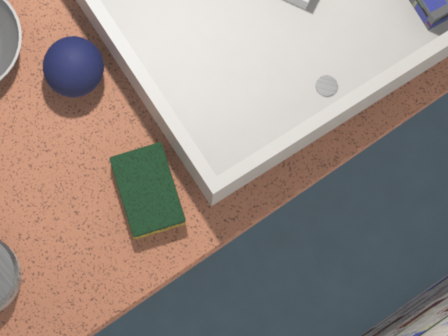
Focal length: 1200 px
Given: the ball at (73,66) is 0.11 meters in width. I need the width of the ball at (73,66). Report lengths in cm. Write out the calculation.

Actual span = 11.0 cm (your figure)
Answer: 11.0 cm
